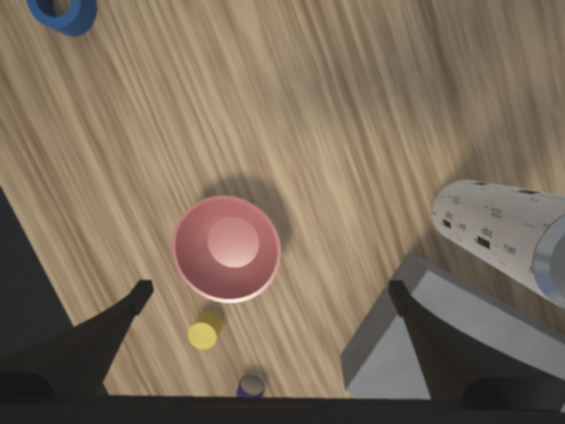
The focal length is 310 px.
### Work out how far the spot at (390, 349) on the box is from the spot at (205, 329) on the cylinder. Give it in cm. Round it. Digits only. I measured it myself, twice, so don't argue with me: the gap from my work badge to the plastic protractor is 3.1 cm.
16

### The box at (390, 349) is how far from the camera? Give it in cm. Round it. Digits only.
25

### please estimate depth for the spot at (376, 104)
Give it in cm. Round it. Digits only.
26

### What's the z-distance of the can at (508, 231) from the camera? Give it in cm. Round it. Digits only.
16

